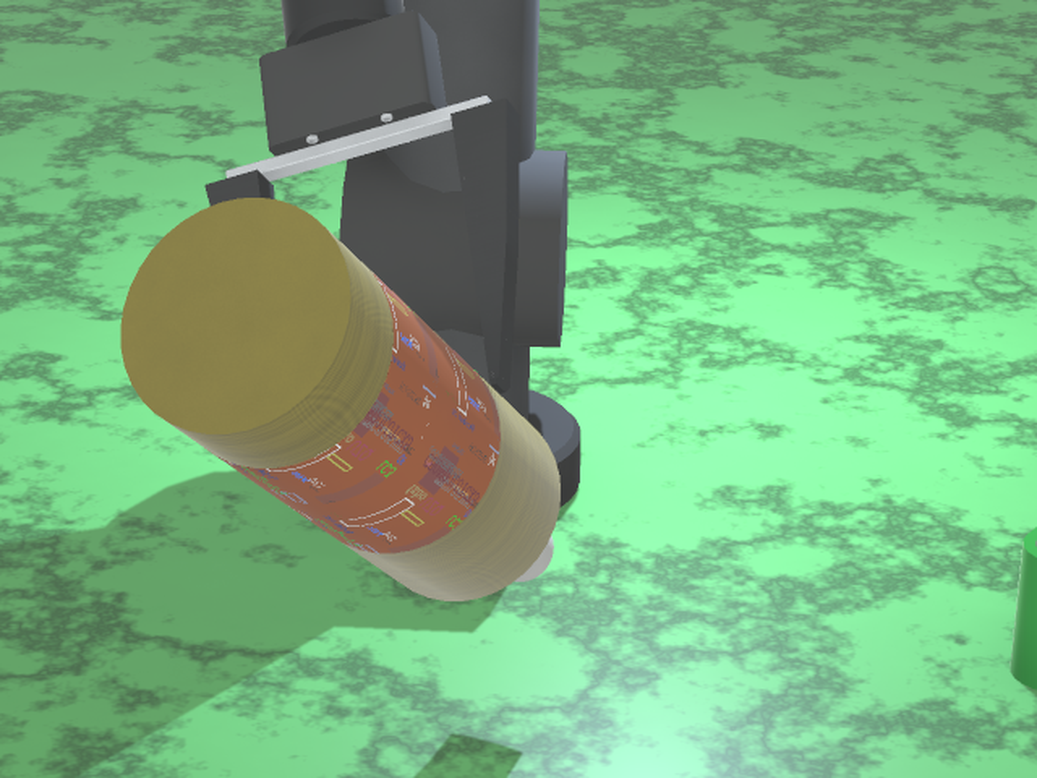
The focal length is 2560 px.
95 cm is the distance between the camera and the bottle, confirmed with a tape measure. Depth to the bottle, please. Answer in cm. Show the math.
Depth ≈ 95.0 cm (as stated)
So the depth is 95.0 cm.
